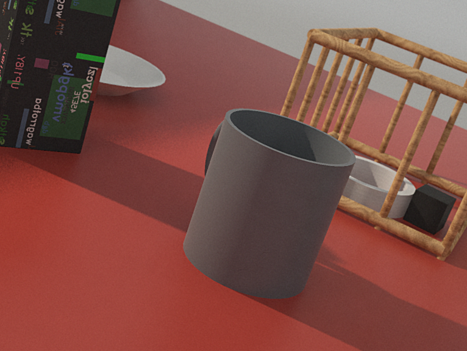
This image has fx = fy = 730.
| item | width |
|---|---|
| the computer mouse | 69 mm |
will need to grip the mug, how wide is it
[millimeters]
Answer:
84 mm
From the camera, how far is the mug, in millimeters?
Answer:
437 mm
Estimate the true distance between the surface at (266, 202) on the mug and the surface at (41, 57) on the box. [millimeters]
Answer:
211 mm
